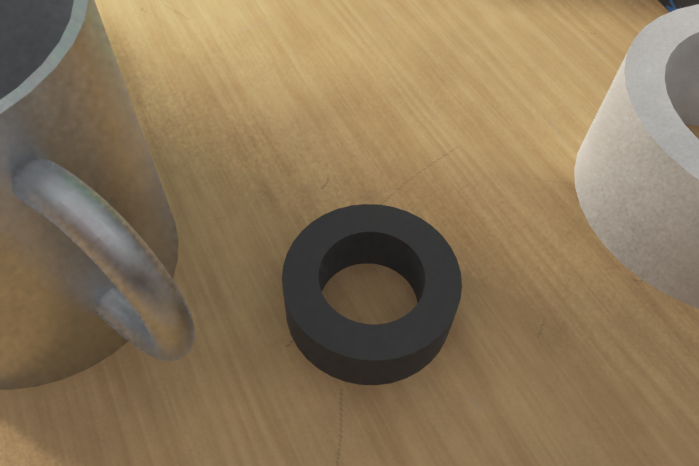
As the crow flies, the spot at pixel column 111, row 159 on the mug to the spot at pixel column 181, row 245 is 6.6 cm.
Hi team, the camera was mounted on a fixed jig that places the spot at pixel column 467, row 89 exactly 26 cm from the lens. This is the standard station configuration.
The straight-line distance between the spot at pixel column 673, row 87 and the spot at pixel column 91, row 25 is 20.5 cm.
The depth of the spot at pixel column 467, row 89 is 26 cm.
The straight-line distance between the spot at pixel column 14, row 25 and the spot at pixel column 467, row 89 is 16.9 cm.
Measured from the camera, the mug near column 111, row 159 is 14.9 cm away.
